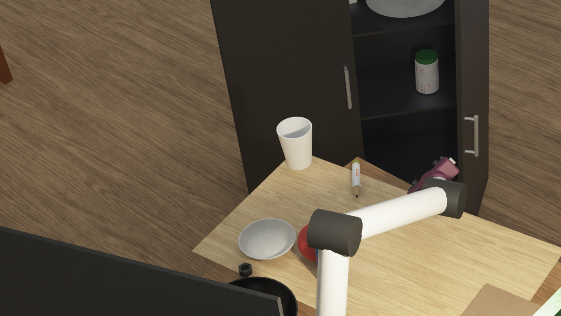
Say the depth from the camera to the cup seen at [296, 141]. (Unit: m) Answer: 2.15m
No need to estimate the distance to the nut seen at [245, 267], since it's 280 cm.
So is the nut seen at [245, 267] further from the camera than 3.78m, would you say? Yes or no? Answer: no
